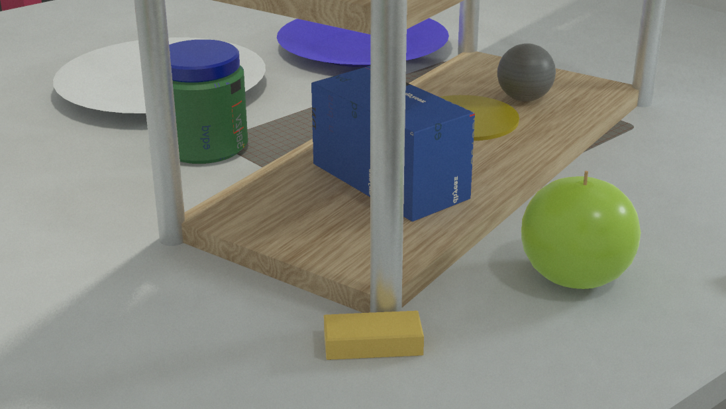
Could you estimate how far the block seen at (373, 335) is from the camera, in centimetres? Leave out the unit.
68.3
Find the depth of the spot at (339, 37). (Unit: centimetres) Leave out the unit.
124.7
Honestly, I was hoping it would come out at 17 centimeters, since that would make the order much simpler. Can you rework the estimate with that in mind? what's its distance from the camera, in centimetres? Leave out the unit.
124.7
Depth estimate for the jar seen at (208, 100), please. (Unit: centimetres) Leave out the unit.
91.6
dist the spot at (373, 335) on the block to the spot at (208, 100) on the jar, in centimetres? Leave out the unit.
32.6
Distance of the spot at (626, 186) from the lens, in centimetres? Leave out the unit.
90.8
